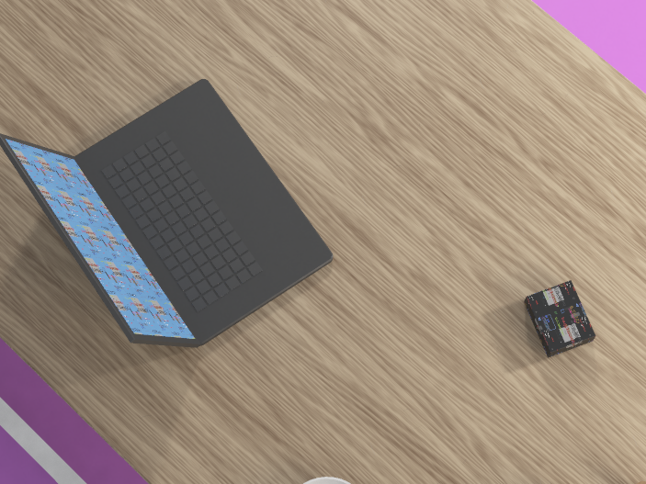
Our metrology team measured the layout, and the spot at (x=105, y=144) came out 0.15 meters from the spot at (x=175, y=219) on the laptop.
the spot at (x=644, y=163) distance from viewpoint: 2.12 meters
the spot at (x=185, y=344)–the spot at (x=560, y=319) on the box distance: 0.49 meters
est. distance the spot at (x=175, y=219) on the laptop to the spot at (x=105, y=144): 0.15 meters
